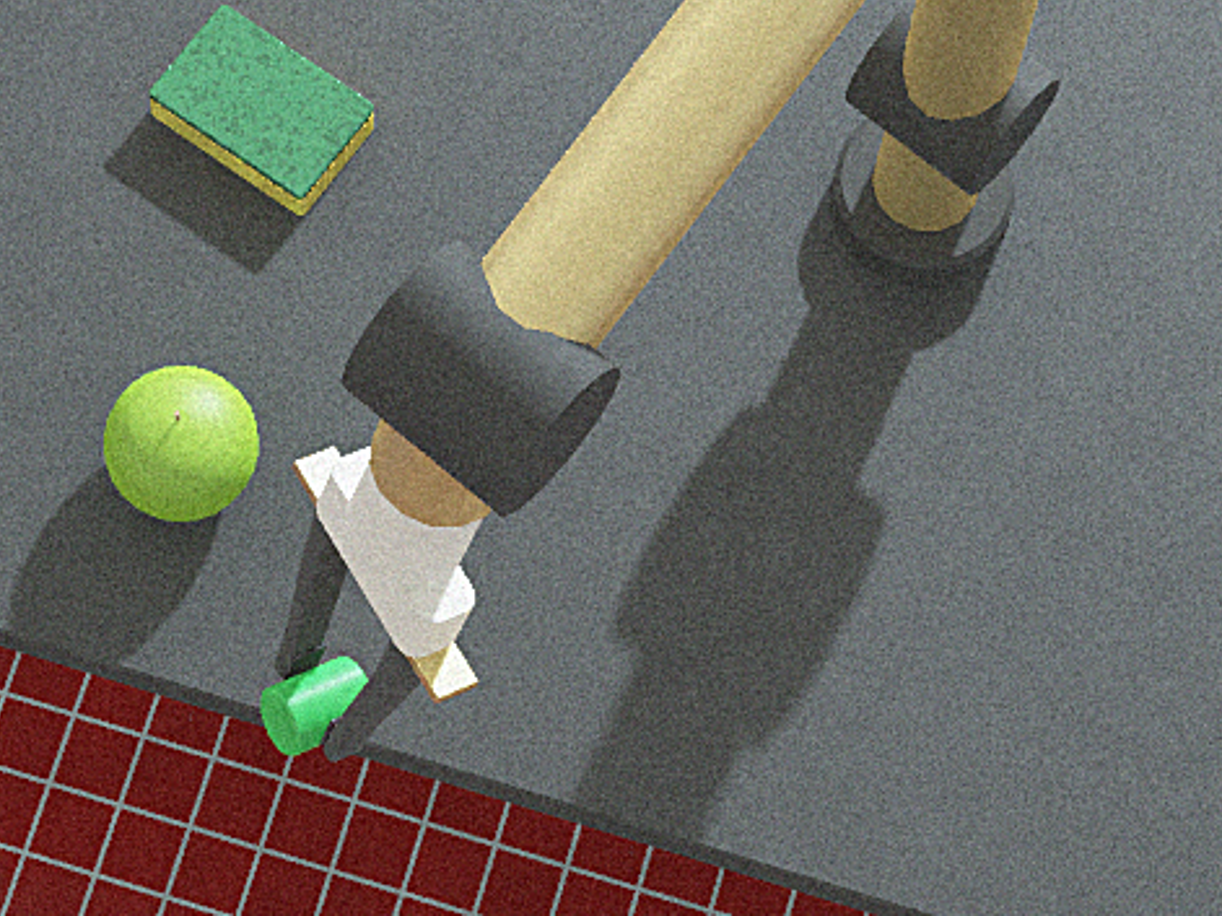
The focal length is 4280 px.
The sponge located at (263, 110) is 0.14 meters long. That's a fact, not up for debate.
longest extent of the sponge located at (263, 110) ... 0.14 meters
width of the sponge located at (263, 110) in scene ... 0.09 meters
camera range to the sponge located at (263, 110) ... 2.96 meters
